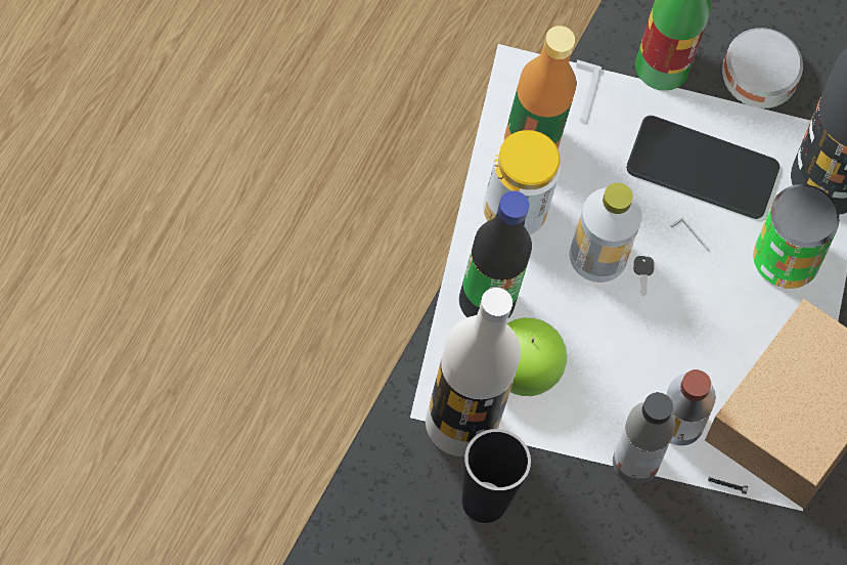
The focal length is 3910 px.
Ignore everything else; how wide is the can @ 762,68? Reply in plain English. About 0.08 m.
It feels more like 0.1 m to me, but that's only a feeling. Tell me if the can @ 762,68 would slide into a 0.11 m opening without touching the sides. yes
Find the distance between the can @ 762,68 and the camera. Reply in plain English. Close to 4.26 m.
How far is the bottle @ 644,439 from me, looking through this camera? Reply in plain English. That's 3.97 m.
